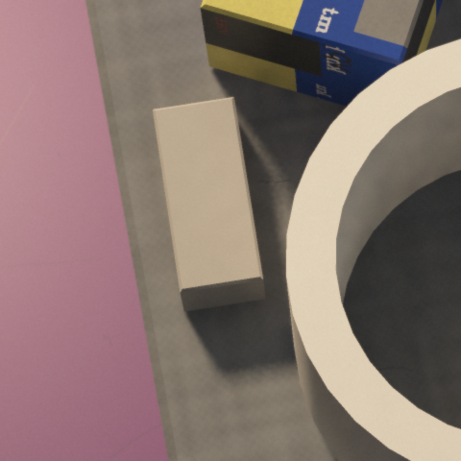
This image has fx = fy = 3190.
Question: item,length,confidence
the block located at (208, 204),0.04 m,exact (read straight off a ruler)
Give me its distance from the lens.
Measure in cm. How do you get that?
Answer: Real size = 4.0 cm, as given
Endpoints: (193, 103), (224, 305)
Size in the image = √((224 - 193)² + (305 - 103)²) = 204 px
Distance from the camera = focal length × real size / size in the image = 3190 × 4.0 / 204 = 62.5 cm
